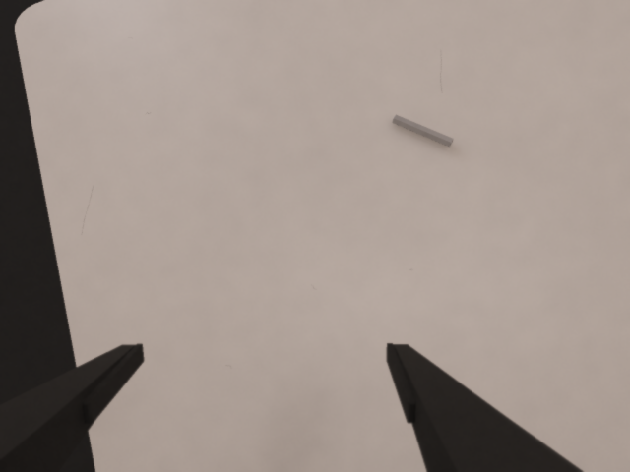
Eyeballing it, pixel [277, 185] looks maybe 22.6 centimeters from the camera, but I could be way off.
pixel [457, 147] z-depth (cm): 20.7
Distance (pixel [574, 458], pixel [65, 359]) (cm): 23.1
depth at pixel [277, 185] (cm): 21
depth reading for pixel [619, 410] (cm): 16.6
